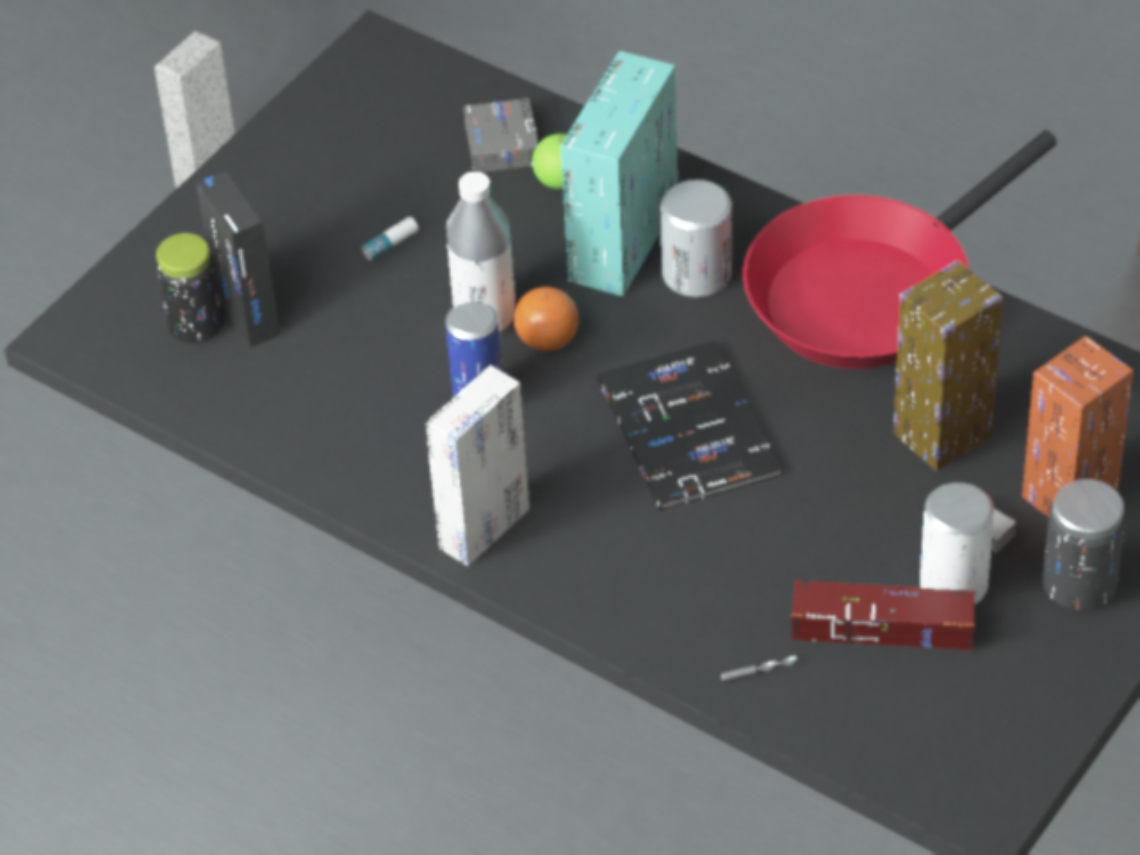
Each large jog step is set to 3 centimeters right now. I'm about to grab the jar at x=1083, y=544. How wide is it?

7 centimeters

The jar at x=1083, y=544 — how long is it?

13 centimeters

